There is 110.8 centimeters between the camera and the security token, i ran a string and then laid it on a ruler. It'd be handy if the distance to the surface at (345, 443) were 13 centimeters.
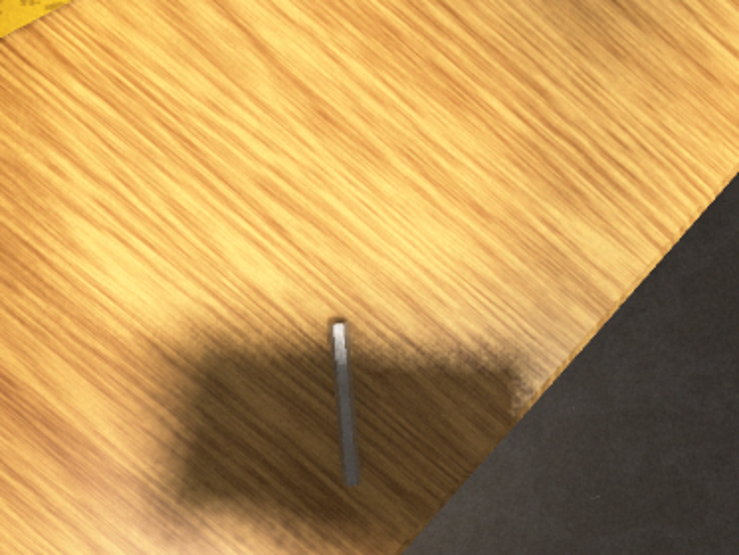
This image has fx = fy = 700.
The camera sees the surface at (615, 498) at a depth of 91.9 centimeters.
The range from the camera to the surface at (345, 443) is 15 centimeters.
